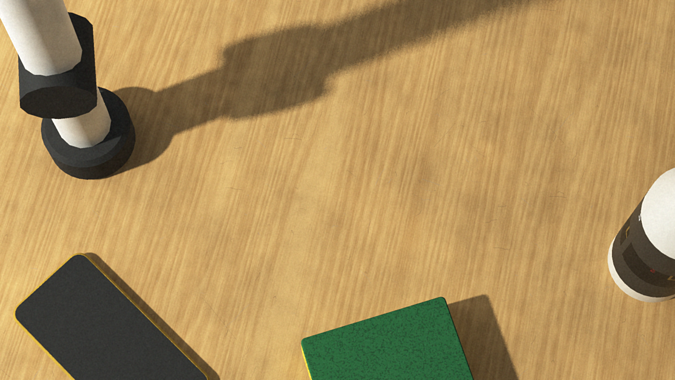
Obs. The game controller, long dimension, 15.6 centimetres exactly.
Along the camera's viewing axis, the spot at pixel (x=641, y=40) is 100.7 centimetres out.
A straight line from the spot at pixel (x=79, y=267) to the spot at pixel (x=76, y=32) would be 19.6 centimetres long.
